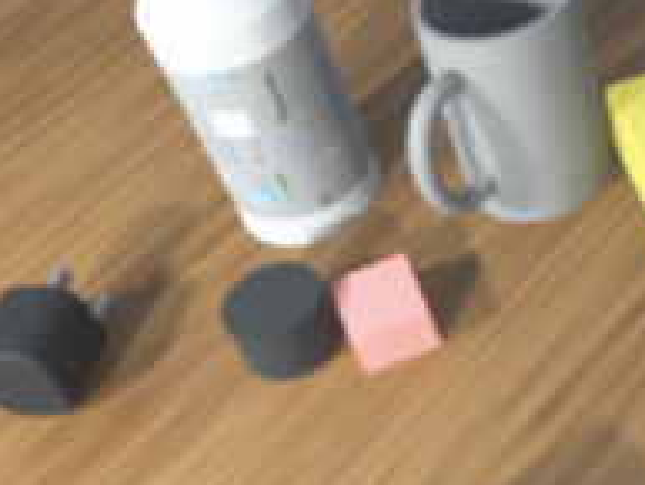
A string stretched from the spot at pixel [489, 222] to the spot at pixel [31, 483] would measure 22 centimeters.
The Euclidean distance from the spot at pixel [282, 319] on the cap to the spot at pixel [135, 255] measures 13 centimeters.
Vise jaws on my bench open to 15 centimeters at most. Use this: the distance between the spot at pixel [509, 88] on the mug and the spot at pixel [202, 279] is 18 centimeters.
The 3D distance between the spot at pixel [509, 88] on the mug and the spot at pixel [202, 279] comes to 18 centimeters.
